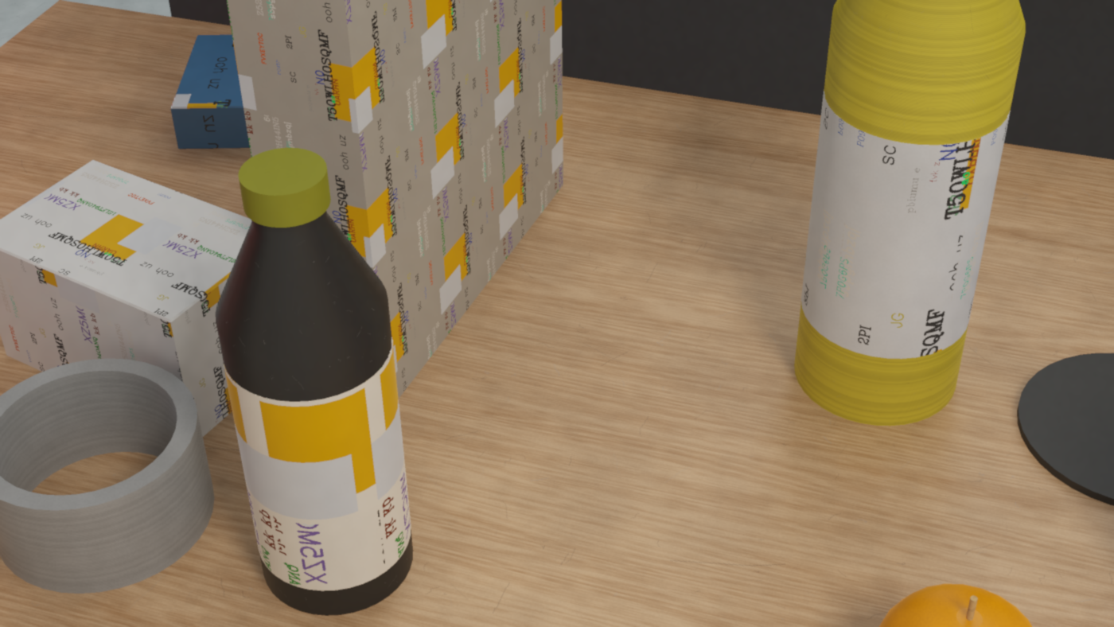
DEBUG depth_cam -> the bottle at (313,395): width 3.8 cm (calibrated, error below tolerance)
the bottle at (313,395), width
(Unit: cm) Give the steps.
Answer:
True span ~ 3.8 cm (given)
There's nothing to calculate: the width is 3.8 cm.
